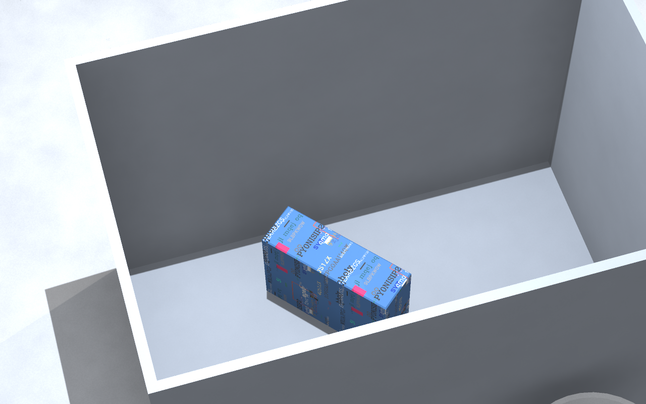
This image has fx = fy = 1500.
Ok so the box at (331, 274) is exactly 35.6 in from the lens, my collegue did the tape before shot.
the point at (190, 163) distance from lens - 35.6 in.
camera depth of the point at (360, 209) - 39.6 in.
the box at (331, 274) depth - 35.6 in.
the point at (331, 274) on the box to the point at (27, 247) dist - 8.8 in.
